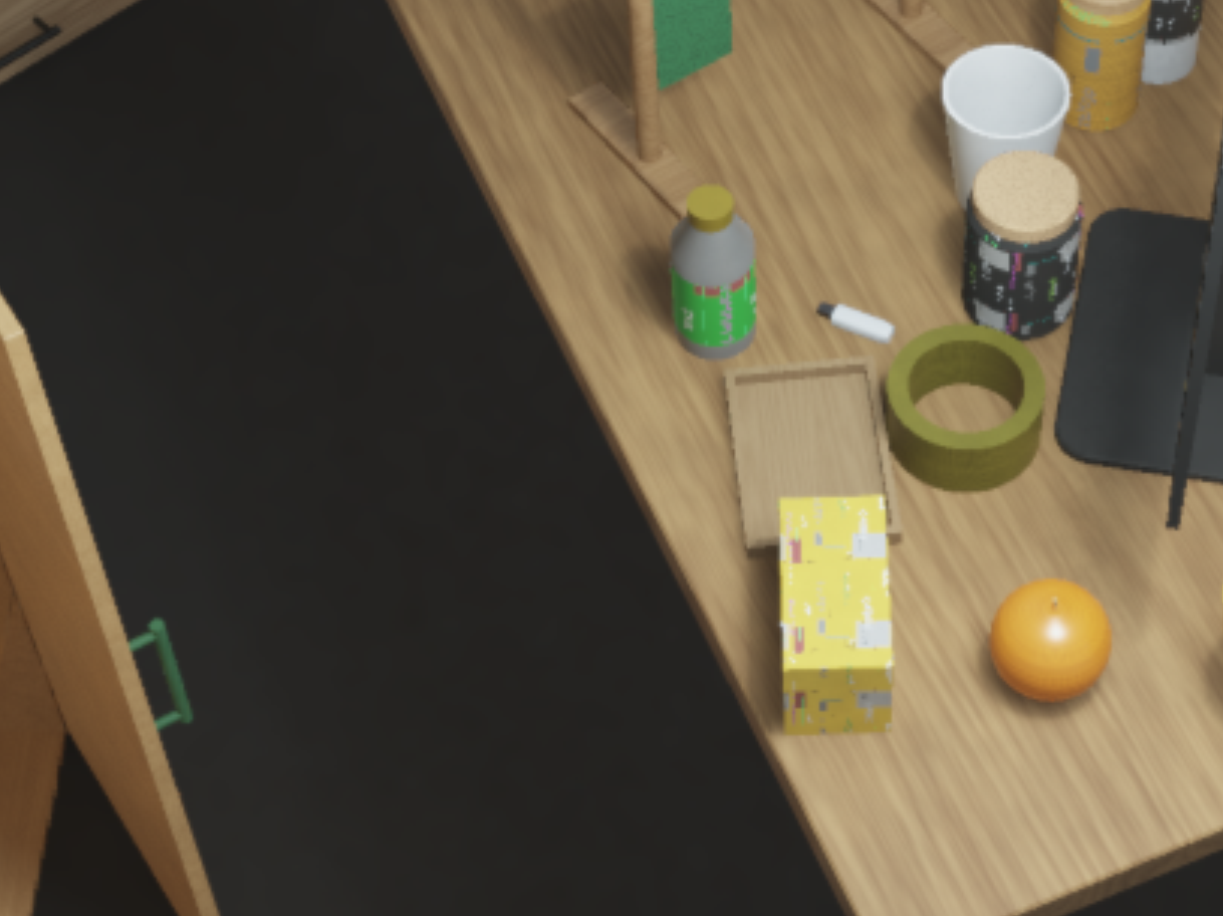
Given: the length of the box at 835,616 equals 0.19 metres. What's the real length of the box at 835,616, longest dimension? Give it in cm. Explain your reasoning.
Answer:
True size = 19.0 cm, as given
Answer: 19.0 cm
